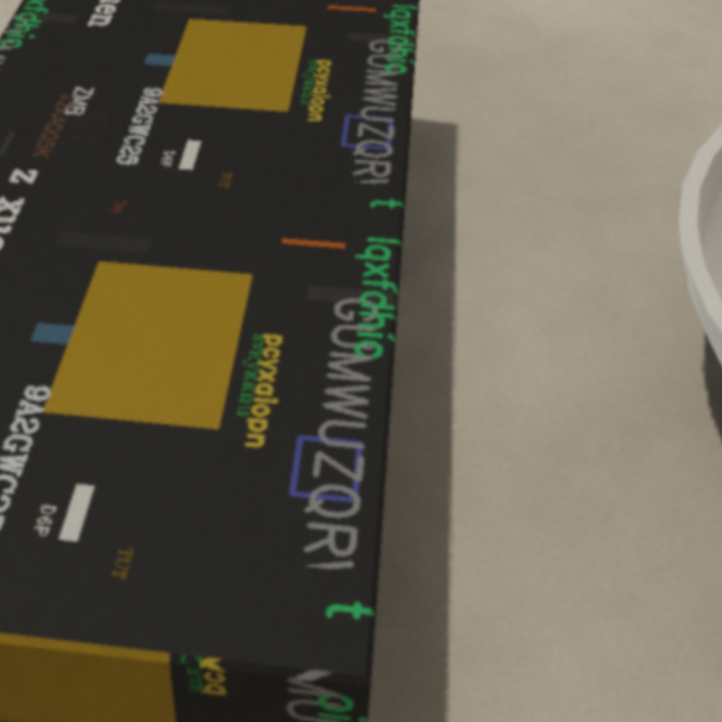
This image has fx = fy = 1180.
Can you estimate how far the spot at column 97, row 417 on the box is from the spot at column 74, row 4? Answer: Close to 0.12 m.
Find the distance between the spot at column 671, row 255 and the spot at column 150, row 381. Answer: I'd say 0.13 m.
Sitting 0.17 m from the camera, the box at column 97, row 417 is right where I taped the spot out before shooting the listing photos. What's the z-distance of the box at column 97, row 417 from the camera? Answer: I'll go with the given 0.17 m.
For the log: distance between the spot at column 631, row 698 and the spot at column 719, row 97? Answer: 0.176 m
